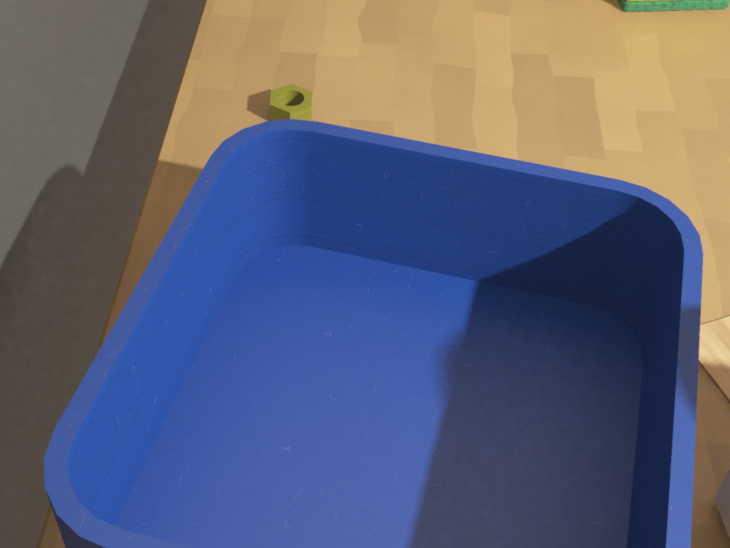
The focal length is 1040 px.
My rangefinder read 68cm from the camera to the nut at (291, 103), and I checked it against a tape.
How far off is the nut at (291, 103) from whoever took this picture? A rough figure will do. 68cm
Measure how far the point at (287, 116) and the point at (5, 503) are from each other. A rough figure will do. 29cm
